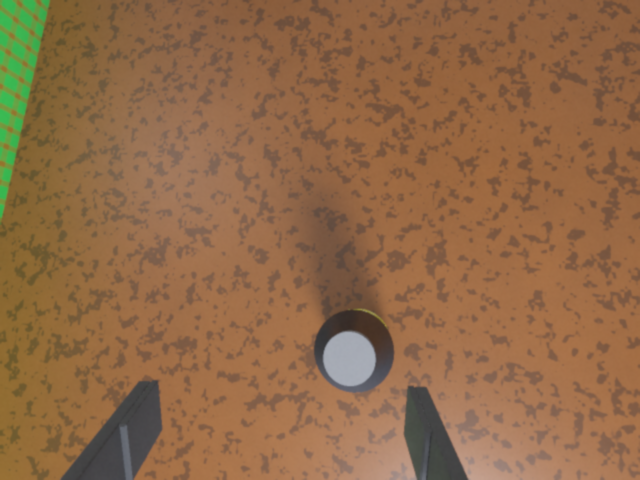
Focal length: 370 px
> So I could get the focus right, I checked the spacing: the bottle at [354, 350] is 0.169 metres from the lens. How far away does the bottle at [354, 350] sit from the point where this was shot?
The camera sees the bottle at [354, 350] at a depth of 0.169 metres.
